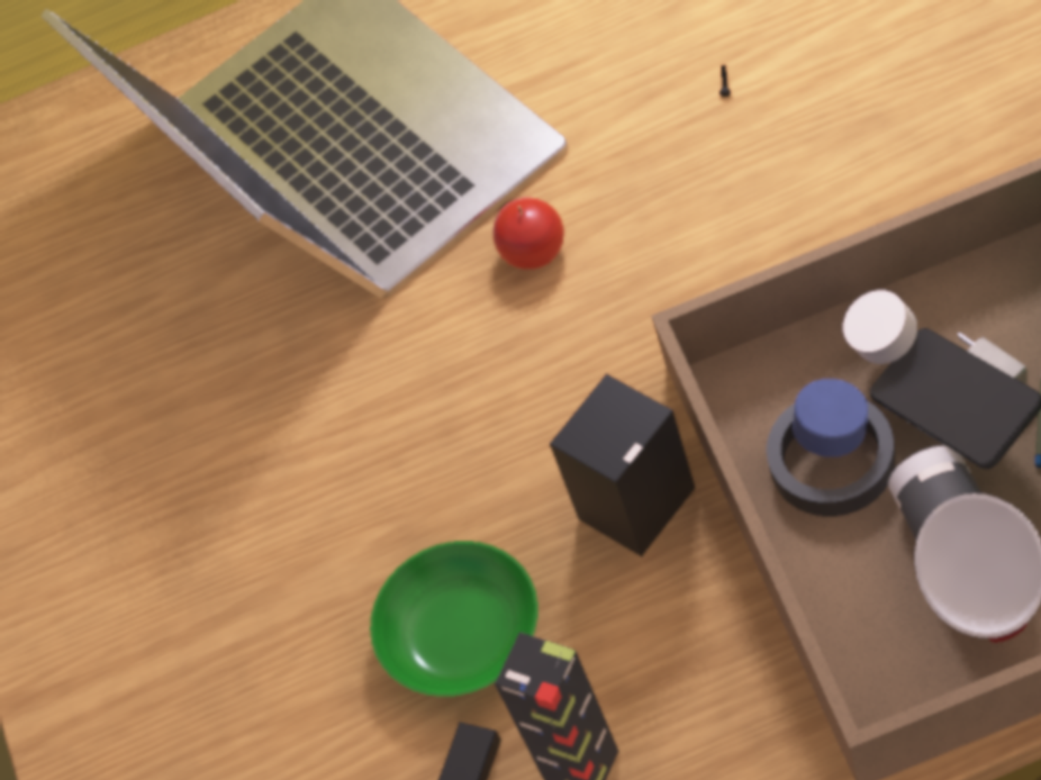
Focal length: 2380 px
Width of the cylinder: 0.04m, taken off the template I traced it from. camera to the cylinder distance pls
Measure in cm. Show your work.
Physical span ≈ 4.0 cm (your figure)
Endpoints: (793, 417), (867, 417)
Span in the image = 867 − 793 = 74 px
Distance from the camera = focal length × physical span / span in the image = 2380 × 4.0 / 74 = 128.6 cm
